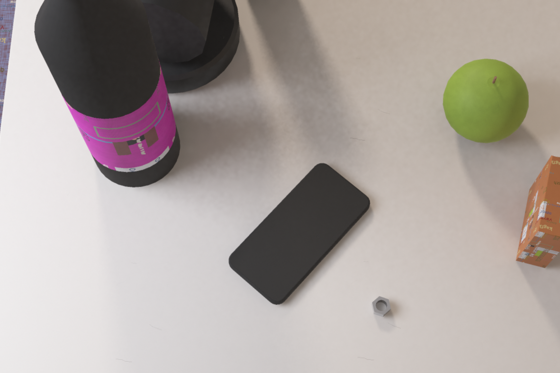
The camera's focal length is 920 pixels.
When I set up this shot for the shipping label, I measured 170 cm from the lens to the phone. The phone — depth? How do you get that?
Depth: about 170.0 cm (given)
There's nothing to calculate: the depth is 170.0 cm.
